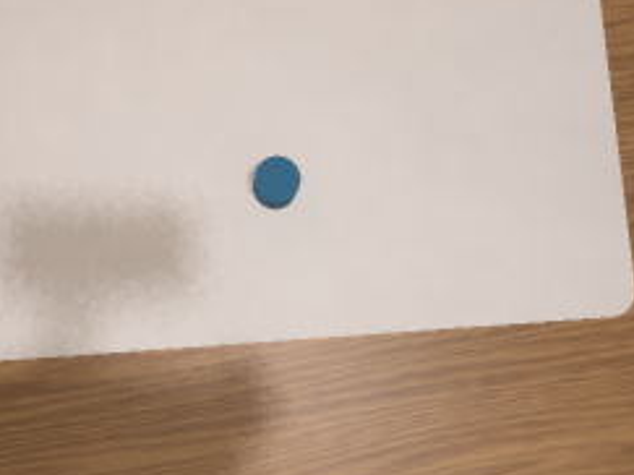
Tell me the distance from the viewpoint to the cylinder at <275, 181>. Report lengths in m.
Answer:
around 0.393 m
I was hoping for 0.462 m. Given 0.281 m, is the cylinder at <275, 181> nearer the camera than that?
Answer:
no
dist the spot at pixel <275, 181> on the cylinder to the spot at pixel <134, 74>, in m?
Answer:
around 0.093 m
